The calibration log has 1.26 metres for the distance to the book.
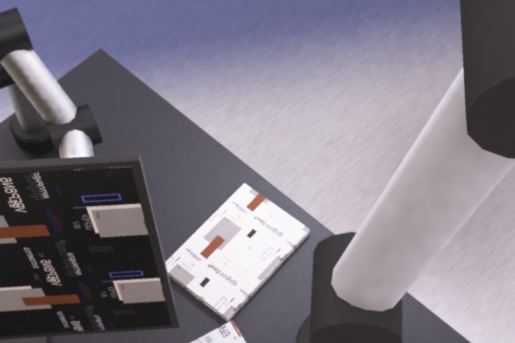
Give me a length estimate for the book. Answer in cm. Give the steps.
Depth ≈ 126.0 cm (given)
Endpoints: (193, 295), (276, 205)
Span in pixels = sqrt((276 - 193)^2 + (295 - 205)^2) = 122 px
Focal length ≈ 890 px
Real span = depth * span in pixels / focal length = 126.0 * 122 / 890 = 17.3 cm
